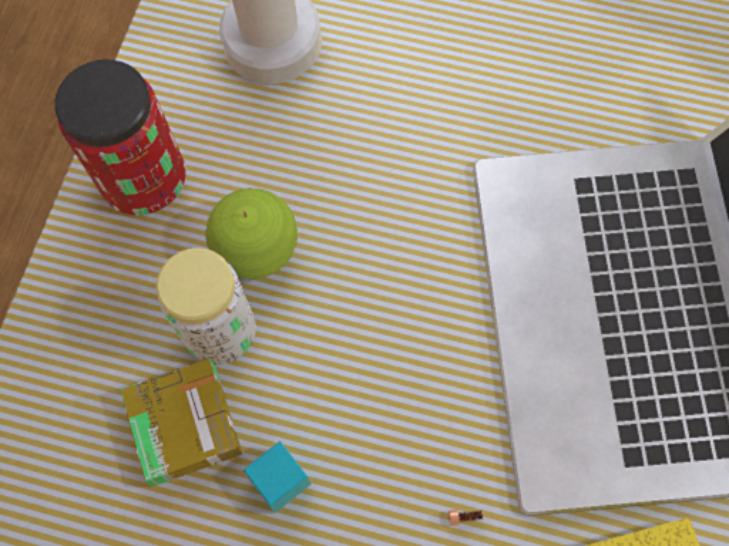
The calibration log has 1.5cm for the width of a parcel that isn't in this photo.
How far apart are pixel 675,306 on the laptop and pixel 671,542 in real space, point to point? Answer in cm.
Approx. 20.3cm.

